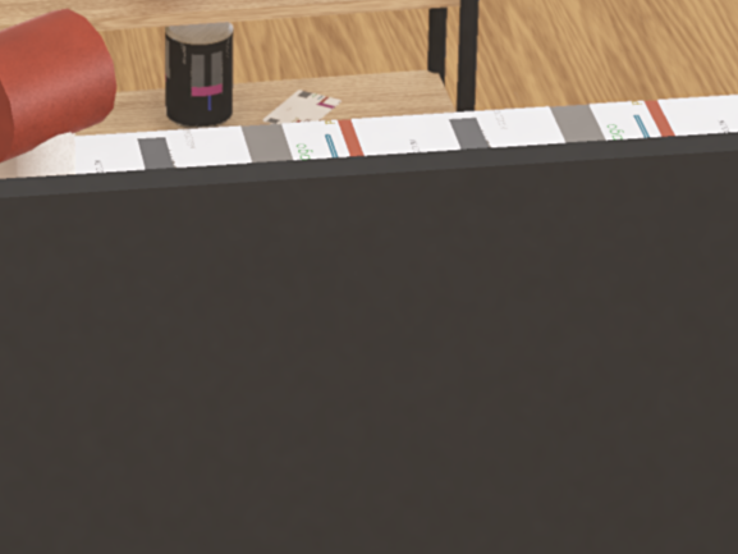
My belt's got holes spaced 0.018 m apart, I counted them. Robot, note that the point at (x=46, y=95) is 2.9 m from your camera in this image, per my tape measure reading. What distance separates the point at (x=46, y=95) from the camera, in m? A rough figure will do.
2.9

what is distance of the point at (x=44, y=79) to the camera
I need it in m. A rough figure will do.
2.9

